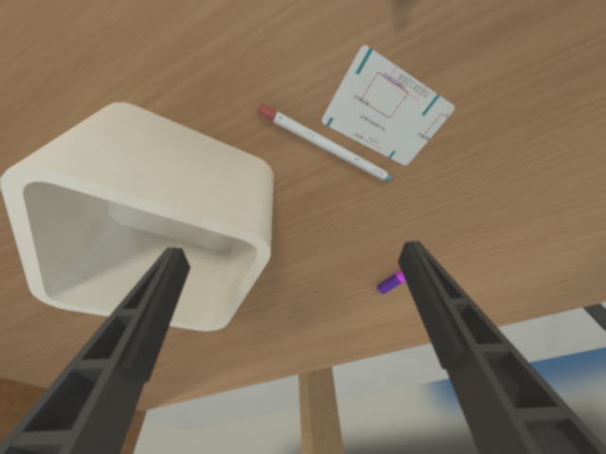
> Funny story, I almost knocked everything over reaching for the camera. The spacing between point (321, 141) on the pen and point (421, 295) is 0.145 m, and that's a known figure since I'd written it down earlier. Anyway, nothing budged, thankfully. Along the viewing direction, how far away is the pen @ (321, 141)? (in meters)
0.199
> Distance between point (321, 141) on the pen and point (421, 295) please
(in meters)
0.145
